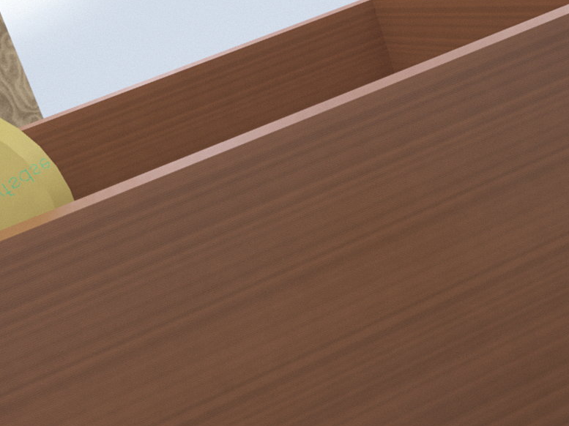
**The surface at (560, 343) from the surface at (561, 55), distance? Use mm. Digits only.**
84

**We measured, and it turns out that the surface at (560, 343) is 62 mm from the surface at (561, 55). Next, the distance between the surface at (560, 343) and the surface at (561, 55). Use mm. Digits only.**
62

